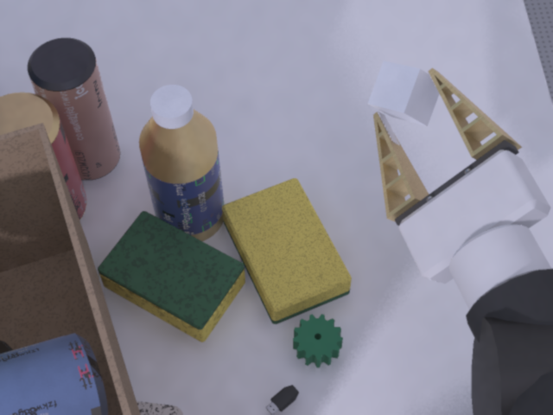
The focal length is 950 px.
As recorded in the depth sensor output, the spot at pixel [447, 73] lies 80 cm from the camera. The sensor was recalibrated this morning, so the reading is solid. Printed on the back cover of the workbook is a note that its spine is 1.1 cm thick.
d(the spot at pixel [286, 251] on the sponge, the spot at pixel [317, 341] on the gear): 7 cm.
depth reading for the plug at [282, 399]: 64.9 cm.
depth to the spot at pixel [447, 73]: 80 cm.
